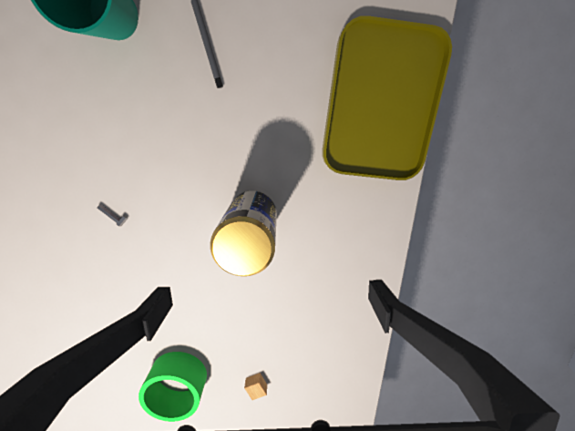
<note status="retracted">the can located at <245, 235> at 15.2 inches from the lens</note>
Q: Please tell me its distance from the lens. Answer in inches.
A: 11.5 inches
